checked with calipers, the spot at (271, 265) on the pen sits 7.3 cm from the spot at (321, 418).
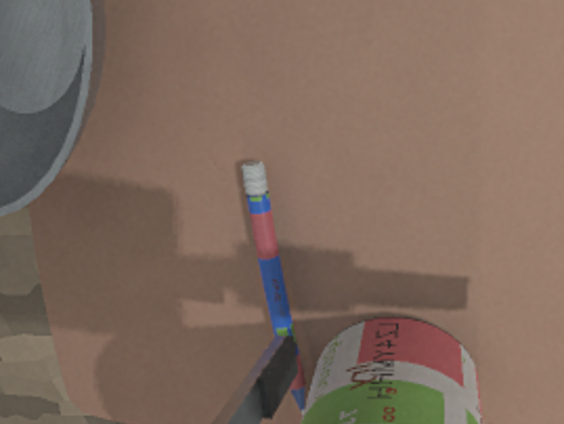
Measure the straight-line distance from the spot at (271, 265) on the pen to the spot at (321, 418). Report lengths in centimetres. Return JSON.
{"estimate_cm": 7.3}
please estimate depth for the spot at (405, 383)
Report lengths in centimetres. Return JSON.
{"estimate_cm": 21}
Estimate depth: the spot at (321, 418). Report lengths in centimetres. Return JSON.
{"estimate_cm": 20.8}
